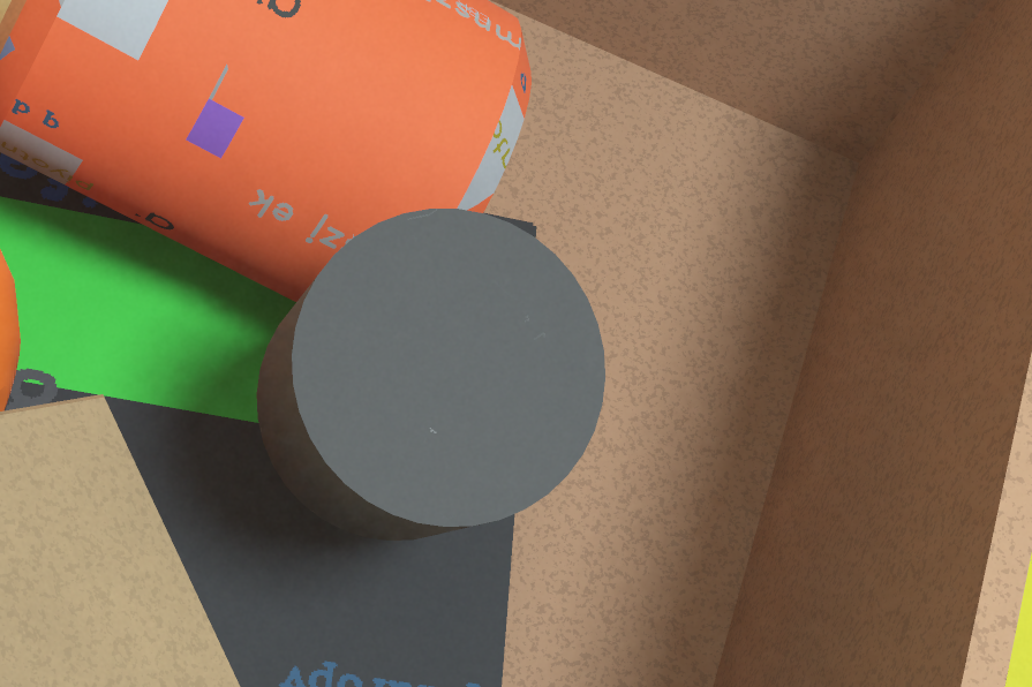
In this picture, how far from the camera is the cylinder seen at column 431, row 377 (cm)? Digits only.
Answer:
26.6
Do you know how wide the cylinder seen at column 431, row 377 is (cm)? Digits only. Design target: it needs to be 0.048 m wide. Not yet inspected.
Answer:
4.6
